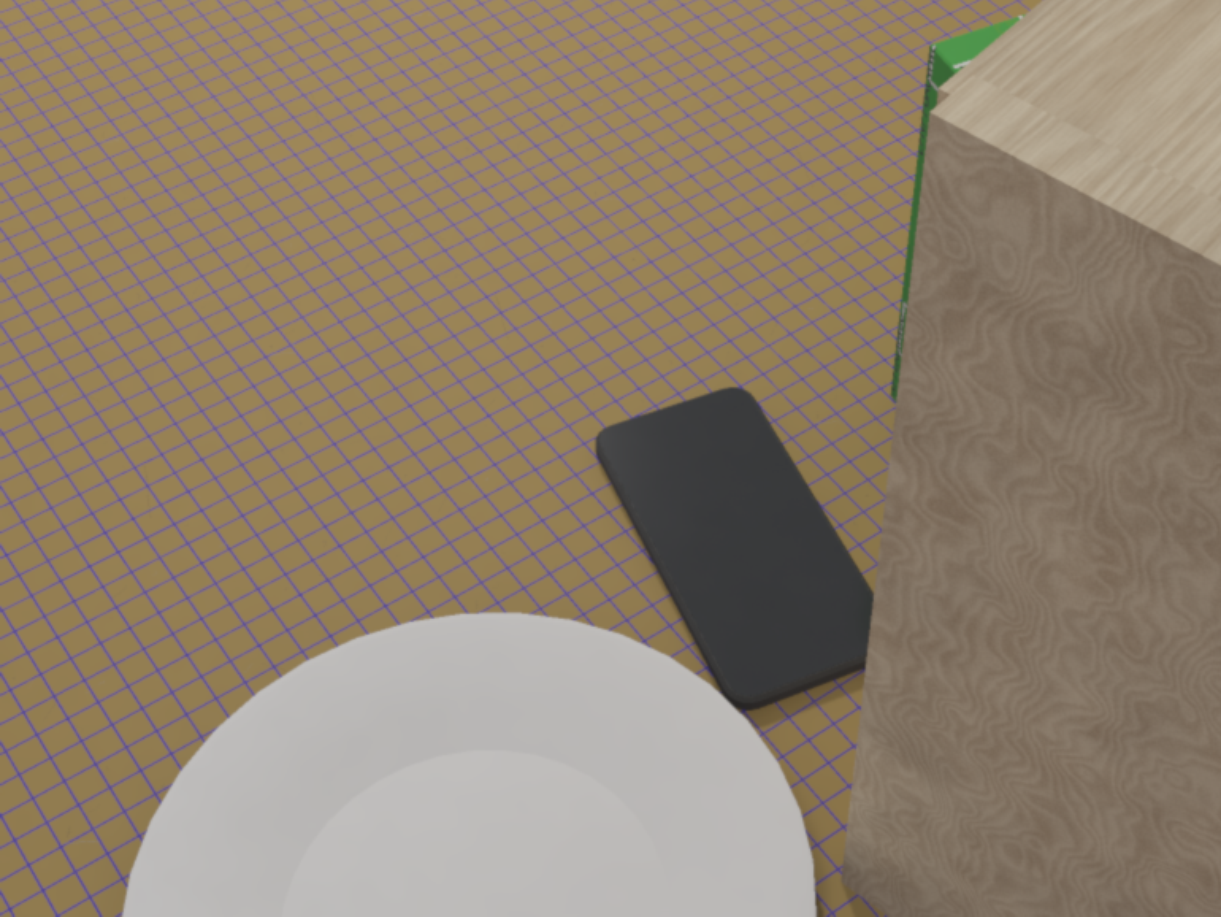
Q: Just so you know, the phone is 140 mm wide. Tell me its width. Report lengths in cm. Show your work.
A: Actual size ≈ 14.0 cm (as stated)
Answer: 14.0 cm
